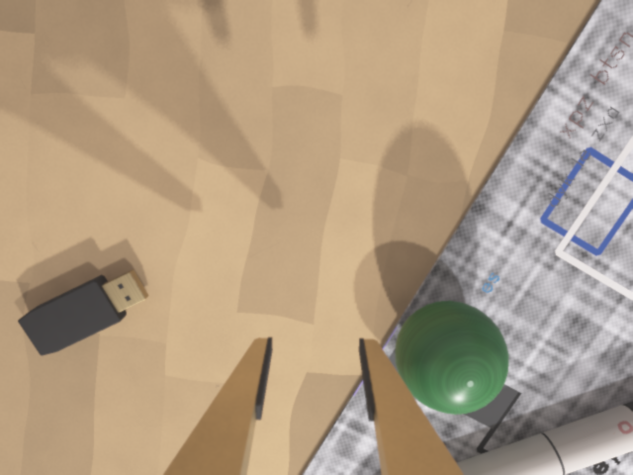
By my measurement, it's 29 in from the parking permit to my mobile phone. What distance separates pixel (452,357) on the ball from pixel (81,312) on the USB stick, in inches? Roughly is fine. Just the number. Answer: 5
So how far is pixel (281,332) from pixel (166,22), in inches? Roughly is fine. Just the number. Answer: 5
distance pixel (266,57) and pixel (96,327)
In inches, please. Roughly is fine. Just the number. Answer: 5
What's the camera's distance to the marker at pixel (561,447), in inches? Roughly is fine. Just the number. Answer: 7
